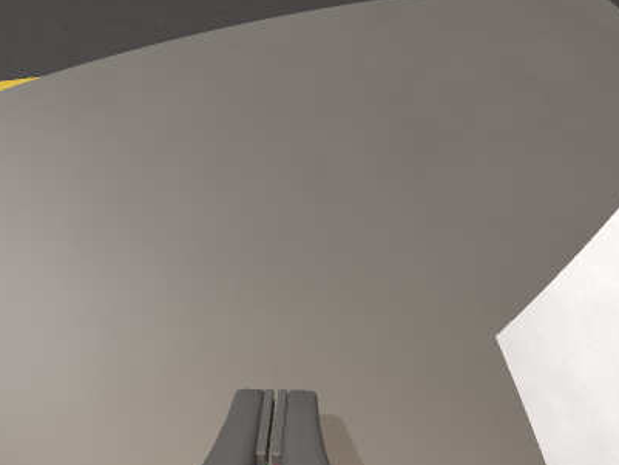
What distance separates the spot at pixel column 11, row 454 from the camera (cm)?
10.4

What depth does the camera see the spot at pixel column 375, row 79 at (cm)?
19.1

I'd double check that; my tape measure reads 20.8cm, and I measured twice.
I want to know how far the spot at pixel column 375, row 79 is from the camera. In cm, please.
20.8

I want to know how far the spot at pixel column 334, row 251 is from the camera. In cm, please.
16

